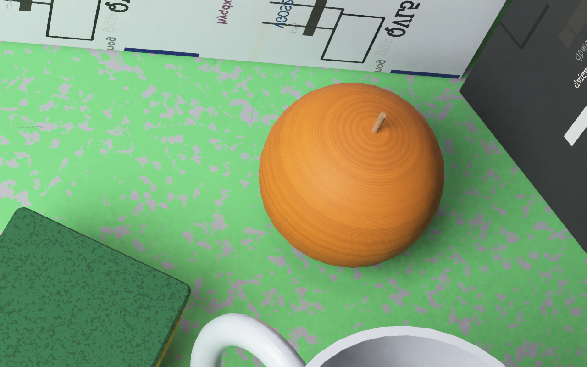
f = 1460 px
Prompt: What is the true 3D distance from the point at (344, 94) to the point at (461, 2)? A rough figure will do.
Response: 7 centimetres

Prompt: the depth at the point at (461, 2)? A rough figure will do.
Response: 57 centimetres

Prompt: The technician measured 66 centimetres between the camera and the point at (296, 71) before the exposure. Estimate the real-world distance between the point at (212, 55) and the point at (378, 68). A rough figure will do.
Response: 8 centimetres

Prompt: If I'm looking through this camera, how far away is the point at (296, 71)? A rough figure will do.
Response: 66 centimetres

